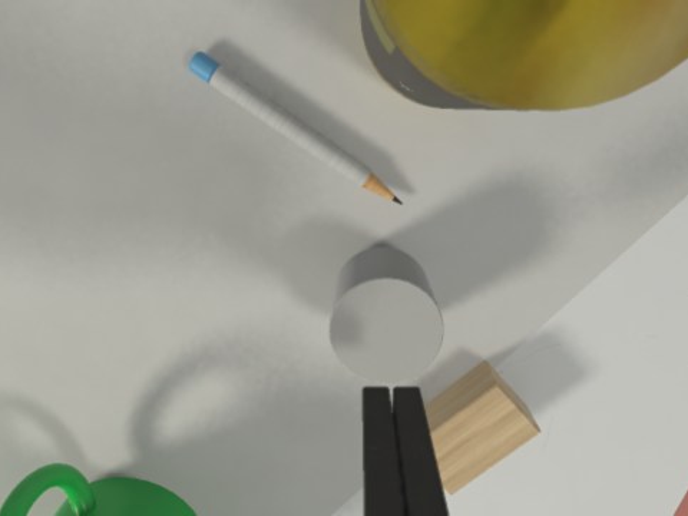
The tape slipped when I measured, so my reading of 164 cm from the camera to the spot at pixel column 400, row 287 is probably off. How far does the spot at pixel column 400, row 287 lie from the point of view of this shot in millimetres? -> ~190 millimetres
